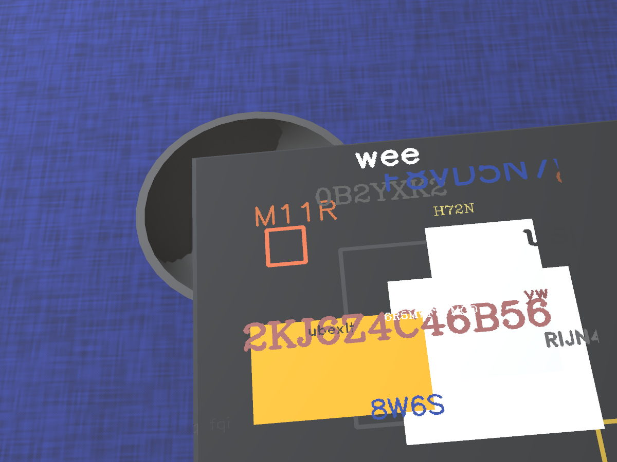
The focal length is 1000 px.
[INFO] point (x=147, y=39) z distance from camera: 0.4m
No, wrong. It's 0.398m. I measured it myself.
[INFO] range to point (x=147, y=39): 0.398m
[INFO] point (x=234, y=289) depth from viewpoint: 0.155m
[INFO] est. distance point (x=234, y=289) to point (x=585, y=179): 0.059m
